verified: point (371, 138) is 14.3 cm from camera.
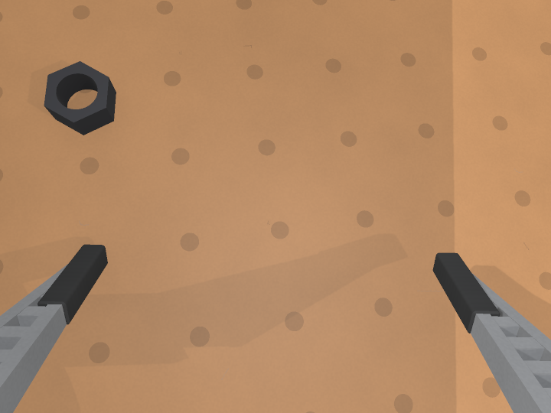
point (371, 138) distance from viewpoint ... 14.3 cm
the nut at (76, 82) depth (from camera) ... 13.3 cm
